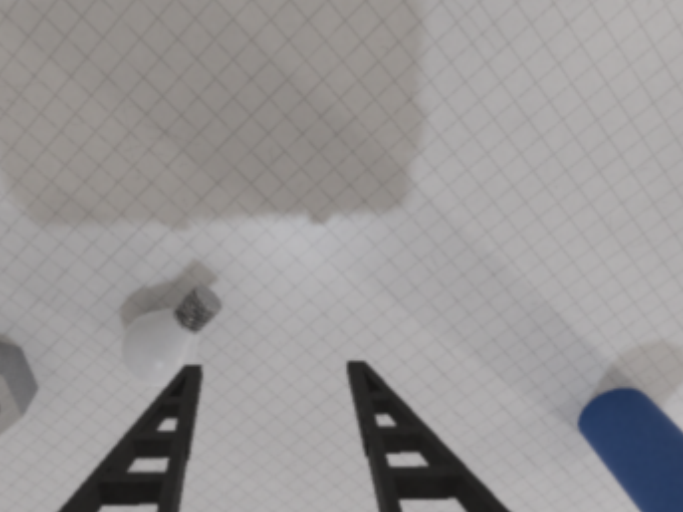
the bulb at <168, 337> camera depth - 8 inches
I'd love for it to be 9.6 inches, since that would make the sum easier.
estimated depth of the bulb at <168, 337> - 8 inches
